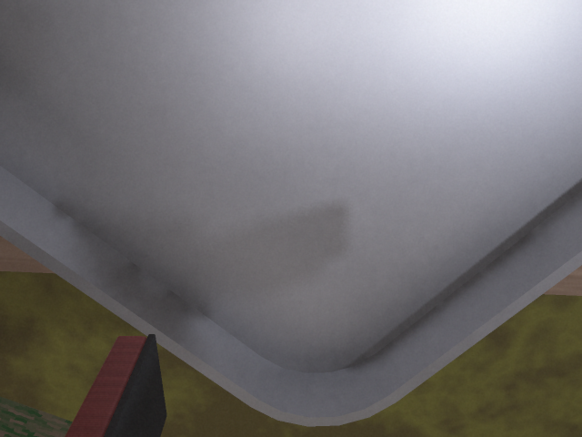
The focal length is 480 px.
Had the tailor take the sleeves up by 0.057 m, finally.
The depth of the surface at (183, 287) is 0.222 m.
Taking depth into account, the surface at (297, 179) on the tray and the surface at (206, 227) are 0.045 m apart.
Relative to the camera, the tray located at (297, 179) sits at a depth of 0.202 m.
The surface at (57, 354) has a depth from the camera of 0.243 m.
